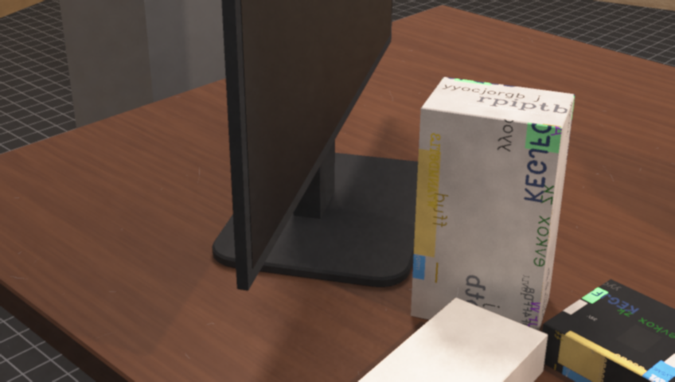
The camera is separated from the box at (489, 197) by 68 cm.
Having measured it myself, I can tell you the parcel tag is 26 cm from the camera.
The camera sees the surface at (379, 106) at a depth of 111 cm.
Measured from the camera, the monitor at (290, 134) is 69 cm away.
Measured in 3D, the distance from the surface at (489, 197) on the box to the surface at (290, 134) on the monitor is 15 cm.
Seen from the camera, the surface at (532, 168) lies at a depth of 65 cm.
